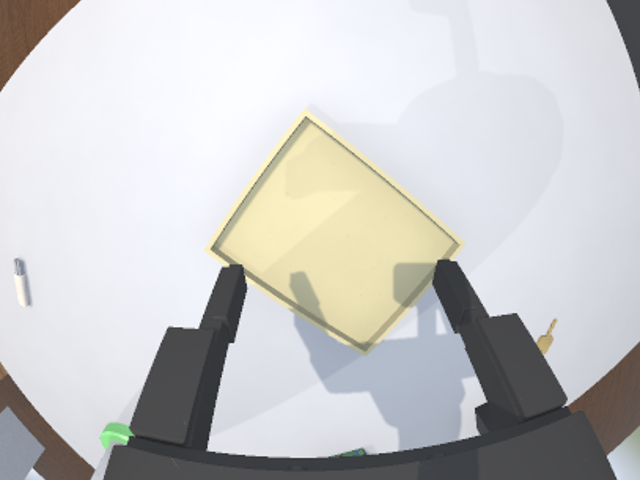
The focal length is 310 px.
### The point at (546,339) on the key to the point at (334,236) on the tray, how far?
About 0.26 m, straight-line.

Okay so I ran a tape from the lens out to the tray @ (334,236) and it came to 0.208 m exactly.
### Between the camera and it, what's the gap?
0.208 m.

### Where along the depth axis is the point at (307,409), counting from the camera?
0.255 m from the camera.

